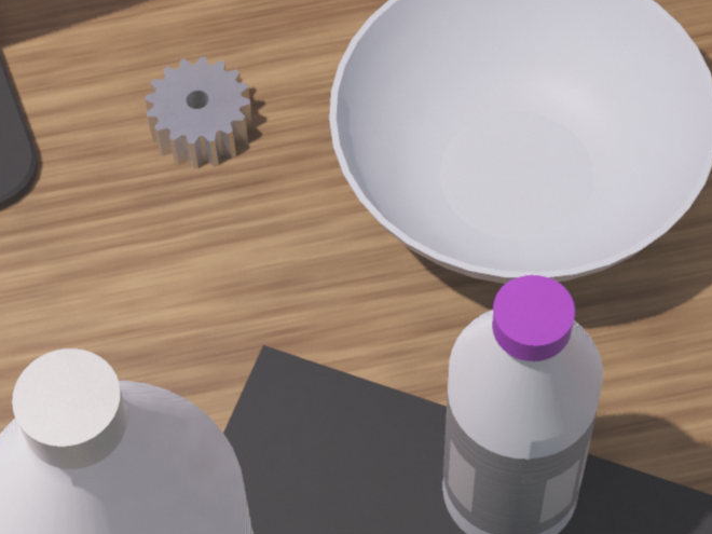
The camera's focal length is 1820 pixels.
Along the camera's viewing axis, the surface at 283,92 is 0.934 meters out.
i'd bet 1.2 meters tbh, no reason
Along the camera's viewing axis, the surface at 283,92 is 0.934 meters out.
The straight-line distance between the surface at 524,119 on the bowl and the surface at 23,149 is 0.252 meters.
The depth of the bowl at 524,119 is 0.918 meters.
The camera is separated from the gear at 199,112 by 0.901 meters.
